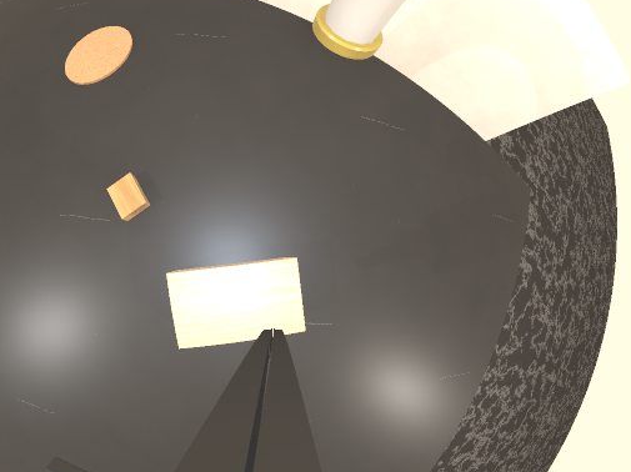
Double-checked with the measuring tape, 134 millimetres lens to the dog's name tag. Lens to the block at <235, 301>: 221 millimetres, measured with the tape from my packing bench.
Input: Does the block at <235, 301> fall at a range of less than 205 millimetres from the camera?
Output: no
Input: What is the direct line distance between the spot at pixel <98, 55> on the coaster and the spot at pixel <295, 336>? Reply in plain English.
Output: Straight line: 425 millimetres.
